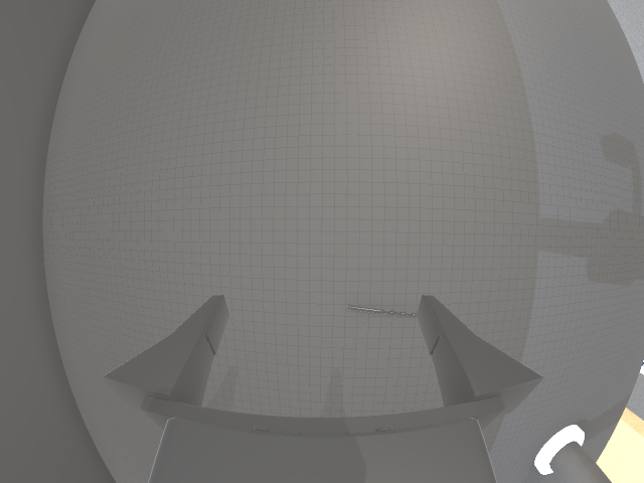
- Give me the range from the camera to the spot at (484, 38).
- About 209 millimetres.
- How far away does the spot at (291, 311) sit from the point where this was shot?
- About 246 millimetres.
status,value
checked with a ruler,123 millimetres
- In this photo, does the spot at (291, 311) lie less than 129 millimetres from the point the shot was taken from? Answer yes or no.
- Yes.
